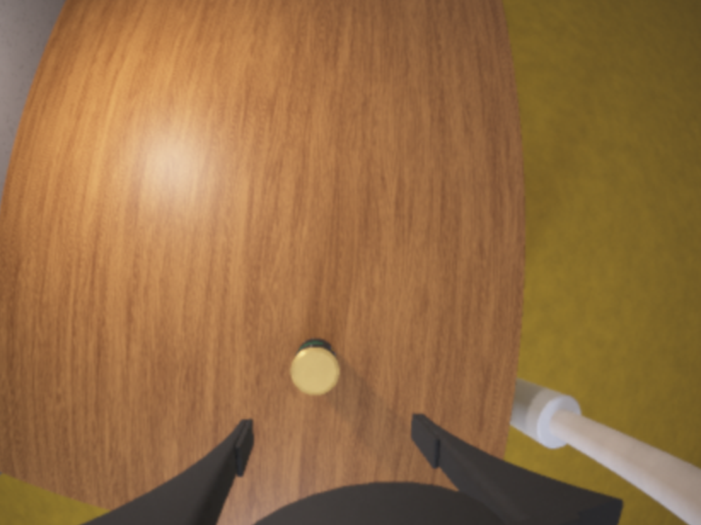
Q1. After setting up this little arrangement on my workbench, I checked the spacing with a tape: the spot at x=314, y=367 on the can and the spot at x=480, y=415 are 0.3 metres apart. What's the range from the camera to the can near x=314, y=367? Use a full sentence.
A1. The can near x=314, y=367 has a depth from the camera of 0.409 metres.

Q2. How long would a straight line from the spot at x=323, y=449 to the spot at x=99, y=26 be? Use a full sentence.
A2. The Euclidean distance from the spot at x=323, y=449 to the spot at x=99, y=26 measures 0.869 metres.

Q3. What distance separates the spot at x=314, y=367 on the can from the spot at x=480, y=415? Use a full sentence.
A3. A straight line from the spot at x=314, y=367 on the can to the spot at x=480, y=415 would be 0.3 metres long.

